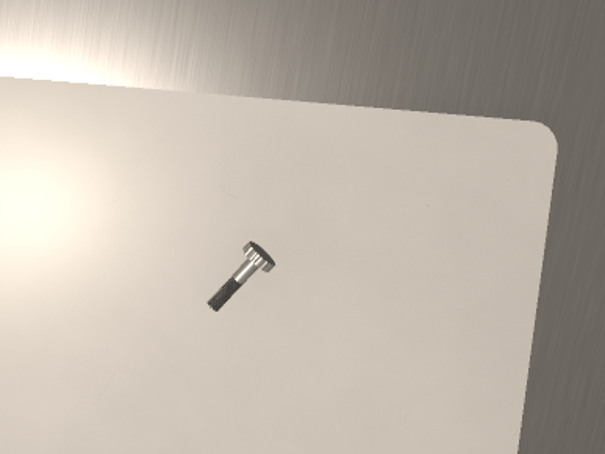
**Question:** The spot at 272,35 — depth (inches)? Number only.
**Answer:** 10.6

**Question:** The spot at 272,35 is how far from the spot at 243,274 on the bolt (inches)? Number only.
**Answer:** 3.8

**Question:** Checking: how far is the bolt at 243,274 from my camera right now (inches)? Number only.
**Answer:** 10.7

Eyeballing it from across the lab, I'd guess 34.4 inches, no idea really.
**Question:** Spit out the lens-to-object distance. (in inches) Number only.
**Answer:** 10.7

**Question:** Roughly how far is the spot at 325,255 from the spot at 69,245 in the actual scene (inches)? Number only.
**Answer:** 4.2

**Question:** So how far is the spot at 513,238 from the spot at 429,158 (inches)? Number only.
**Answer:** 1.9

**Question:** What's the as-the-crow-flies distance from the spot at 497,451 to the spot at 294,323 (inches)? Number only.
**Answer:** 4.2

